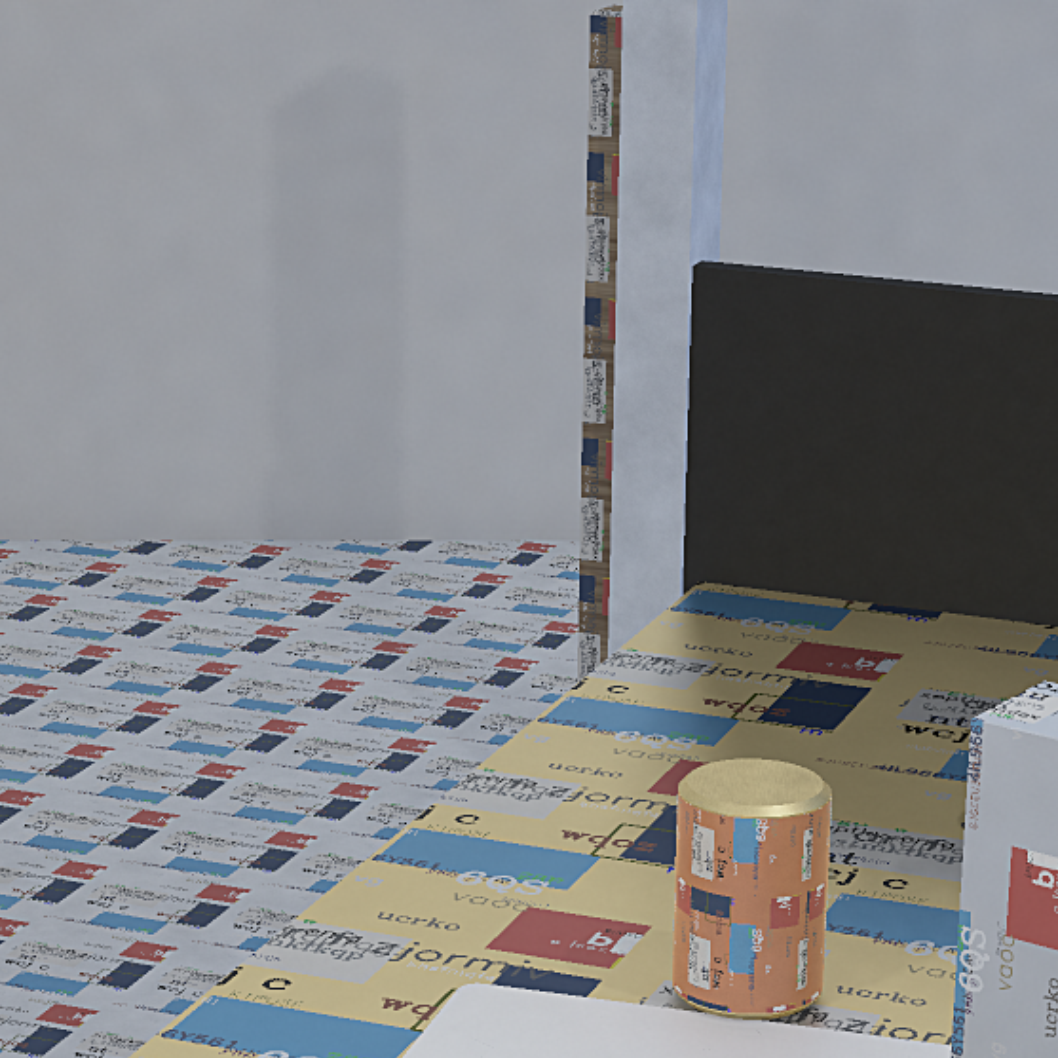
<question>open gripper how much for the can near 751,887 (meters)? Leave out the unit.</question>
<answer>0.07</answer>
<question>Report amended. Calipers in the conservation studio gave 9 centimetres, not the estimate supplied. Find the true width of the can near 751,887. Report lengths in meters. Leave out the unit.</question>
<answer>0.09</answer>
